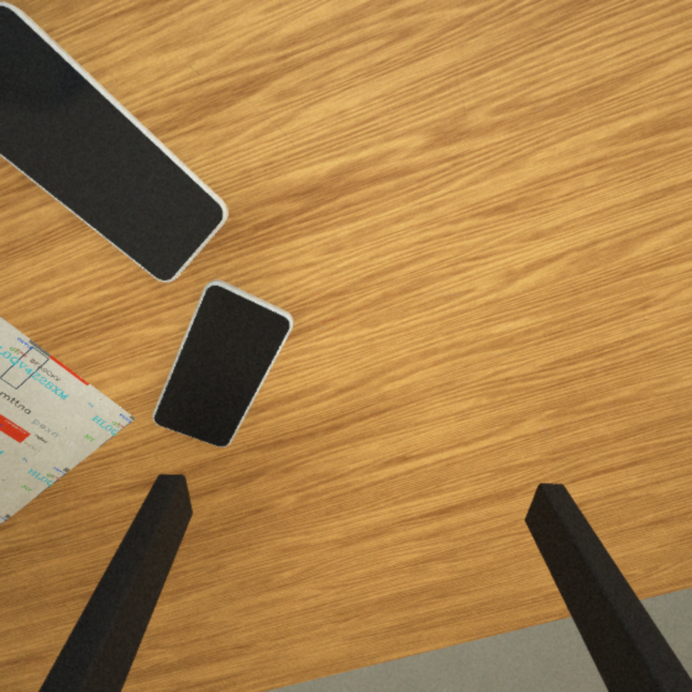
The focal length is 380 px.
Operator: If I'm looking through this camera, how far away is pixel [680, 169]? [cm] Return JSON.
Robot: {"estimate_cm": 26.1}
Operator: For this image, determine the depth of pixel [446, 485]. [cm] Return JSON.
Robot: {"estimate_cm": 38.4}
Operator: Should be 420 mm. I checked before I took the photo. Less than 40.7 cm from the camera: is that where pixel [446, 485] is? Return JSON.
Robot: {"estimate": false}
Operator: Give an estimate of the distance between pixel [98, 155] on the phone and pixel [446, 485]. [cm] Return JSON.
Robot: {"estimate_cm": 42.6}
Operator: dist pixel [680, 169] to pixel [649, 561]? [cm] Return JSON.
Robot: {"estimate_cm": 49.5}
